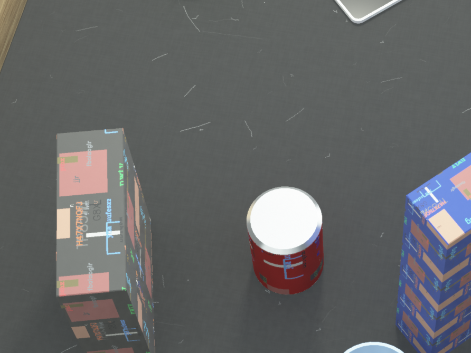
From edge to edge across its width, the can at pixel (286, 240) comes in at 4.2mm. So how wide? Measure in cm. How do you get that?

4.2mm can't be right, so I'll go by the picture.
Depth ≈ 131.3 cm
Edge pixels: (249, 242), (322, 239)
Span in pixels = √((322 − 249)² + (242 − 239)²) = 73 px
Focal length ≈ 1340 px
Physical span = depth × span in pixels ÷ focal length = 131.3 × 73 ÷ 1340 = 7.2 cm
